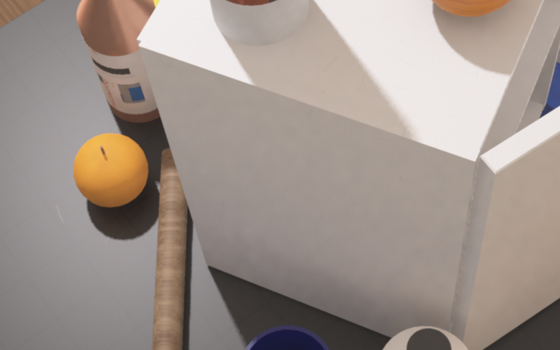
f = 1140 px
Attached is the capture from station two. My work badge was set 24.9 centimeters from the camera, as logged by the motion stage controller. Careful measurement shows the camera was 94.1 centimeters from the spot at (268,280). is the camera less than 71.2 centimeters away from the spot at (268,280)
no
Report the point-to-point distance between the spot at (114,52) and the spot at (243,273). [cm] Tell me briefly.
Straight line: 21.4 centimeters.
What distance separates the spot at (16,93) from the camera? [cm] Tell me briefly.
Depth: 107.5 centimeters.
